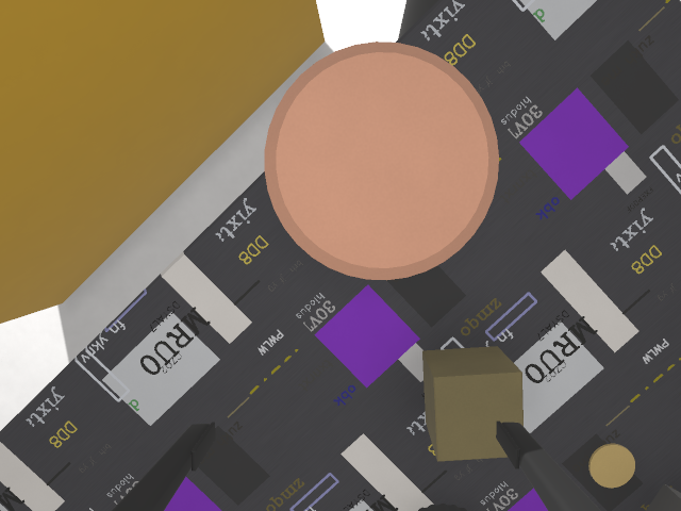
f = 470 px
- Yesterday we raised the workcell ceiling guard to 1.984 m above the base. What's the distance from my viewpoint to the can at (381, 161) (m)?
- Looks like 0.128 m.
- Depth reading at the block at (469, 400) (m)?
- Roughly 0.216 m from the viewpoint.
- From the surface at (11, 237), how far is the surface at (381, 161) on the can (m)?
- Close to 0.806 m.
